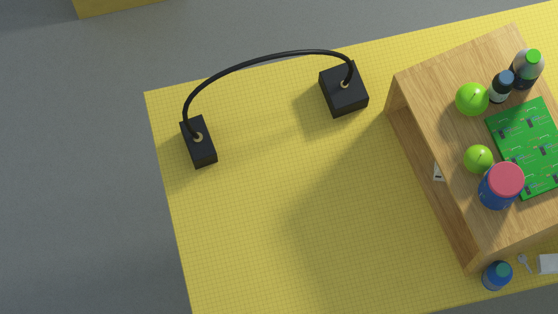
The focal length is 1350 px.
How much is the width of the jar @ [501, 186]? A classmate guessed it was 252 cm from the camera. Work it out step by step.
Depth ≈ 266.7 cm
Opposite edges: (486, 173), (516, 198)
Size in the image = √((516 − 486)² + (198 − 173)²) = 39 px
Real size = depth × size in the image ÷ focal length = 266.7 × 39 ÷ 1350 = 7.7 cm
